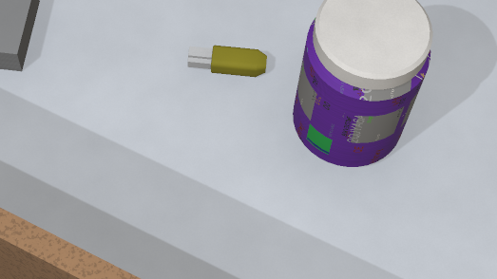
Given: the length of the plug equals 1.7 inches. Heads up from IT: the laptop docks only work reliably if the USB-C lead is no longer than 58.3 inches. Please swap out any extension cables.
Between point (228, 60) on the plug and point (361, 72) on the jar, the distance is 4.6 inches.
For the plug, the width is 0.6 inches.
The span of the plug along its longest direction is 1.7 inches.
